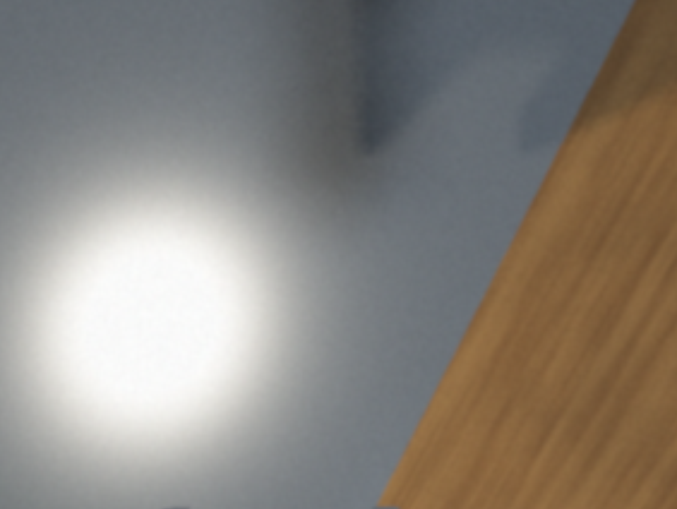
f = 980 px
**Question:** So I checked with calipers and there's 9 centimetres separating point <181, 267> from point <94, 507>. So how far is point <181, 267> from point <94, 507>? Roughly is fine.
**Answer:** 9 centimetres

